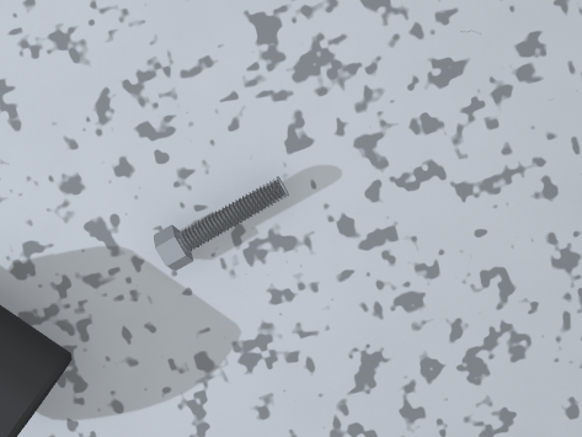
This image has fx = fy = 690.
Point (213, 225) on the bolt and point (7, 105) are 0.081 meters apart.
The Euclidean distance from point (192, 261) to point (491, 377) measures 0.113 meters.
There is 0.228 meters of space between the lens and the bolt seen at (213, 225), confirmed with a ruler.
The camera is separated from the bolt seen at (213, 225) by 0.228 meters.
